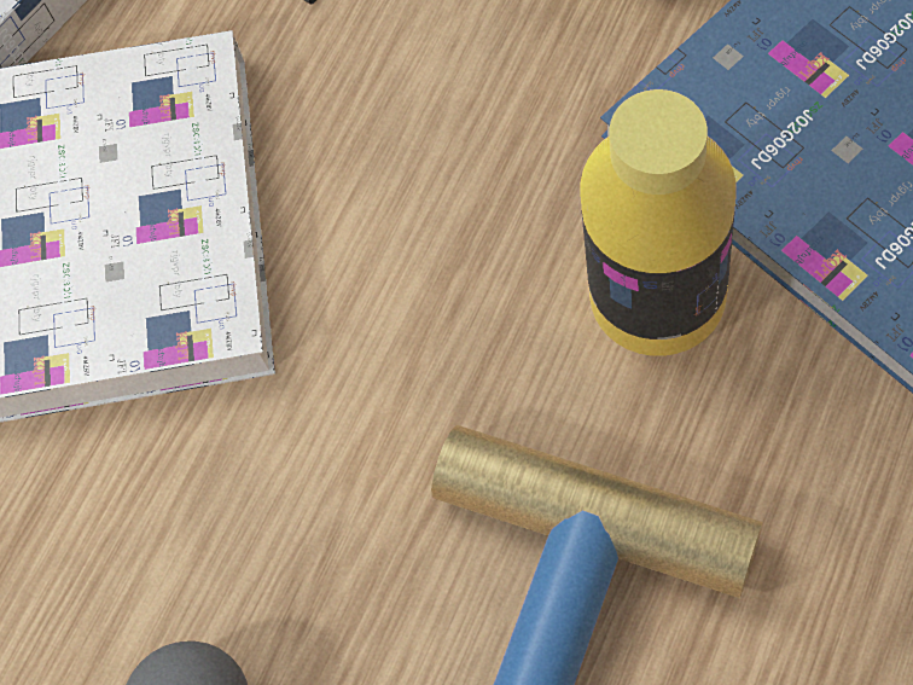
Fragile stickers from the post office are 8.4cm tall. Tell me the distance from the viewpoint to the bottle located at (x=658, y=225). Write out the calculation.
Actual size ≈ 4.9 cm
Edges: (582, 222), (733, 222)
Apparent size = 733 - 582 = 151 px
Focal length ≈ 1610 px
Distance from the camera = focal length × actual size / apparent size = 1610 × 4.9 / 151 = 52.2 cm
